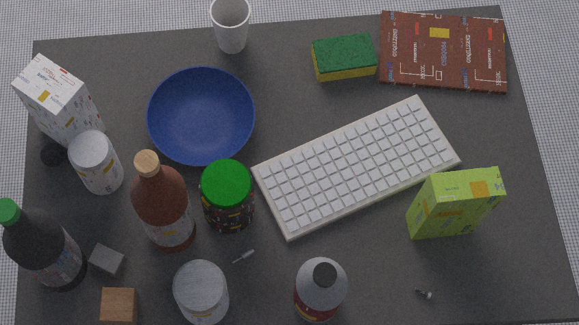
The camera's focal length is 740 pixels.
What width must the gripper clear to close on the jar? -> 7.5 centimetres
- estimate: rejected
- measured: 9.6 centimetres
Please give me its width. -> 9.6 centimetres
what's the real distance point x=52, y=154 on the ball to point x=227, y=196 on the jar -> 40.4 centimetres
